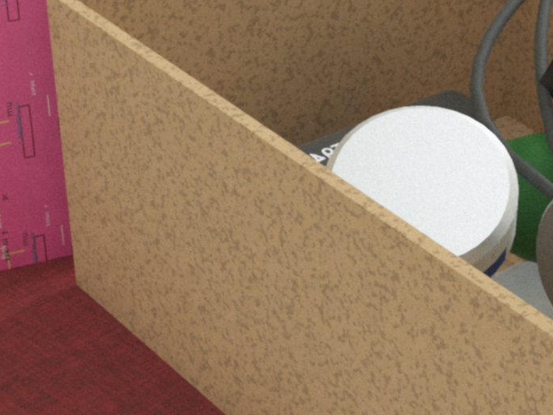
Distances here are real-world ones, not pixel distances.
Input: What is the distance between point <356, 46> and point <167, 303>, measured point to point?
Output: 20.6 cm.
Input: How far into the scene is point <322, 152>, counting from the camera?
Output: 98.7 cm.
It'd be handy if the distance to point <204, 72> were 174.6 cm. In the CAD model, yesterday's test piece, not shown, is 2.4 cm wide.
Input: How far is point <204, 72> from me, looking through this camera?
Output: 100.4 cm.
